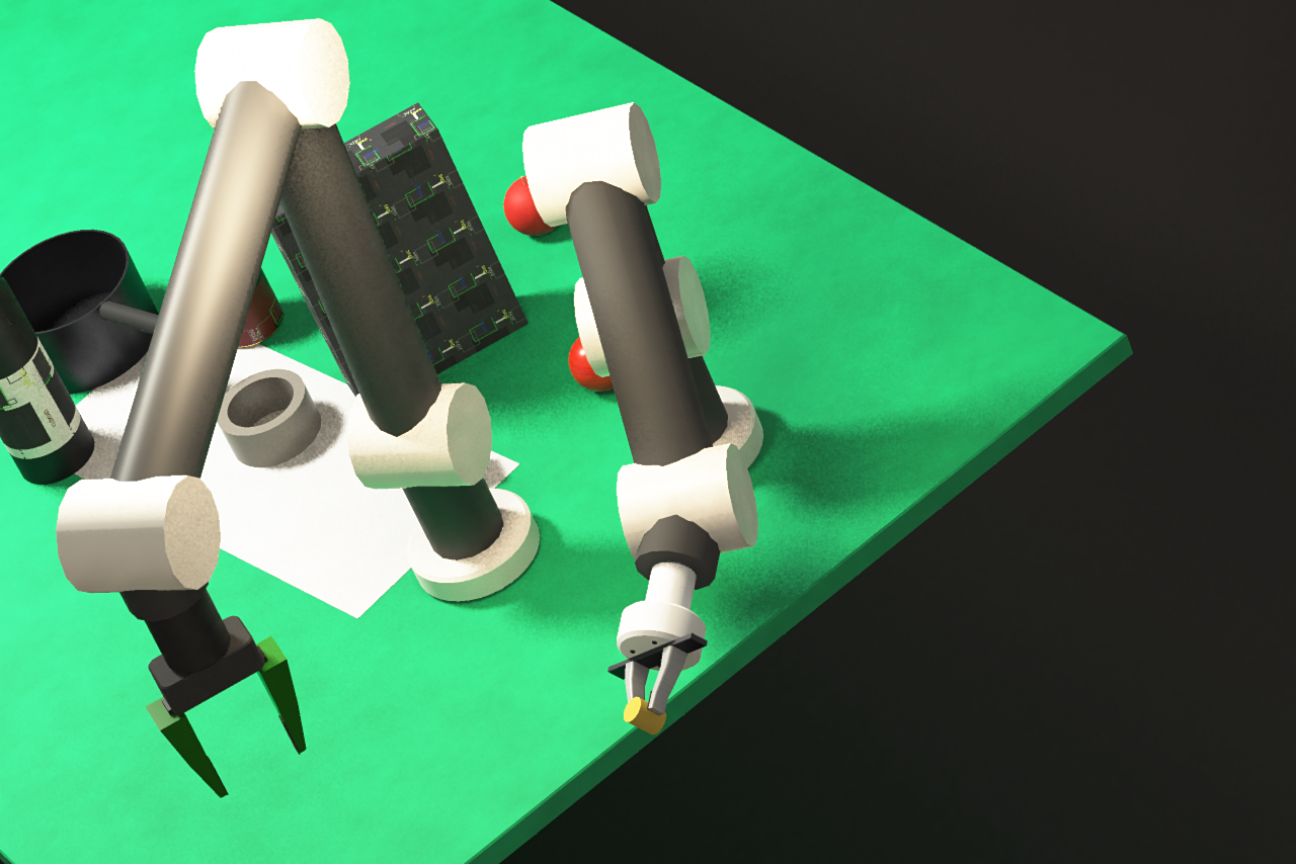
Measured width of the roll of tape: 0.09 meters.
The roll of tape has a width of 0.09 meters.
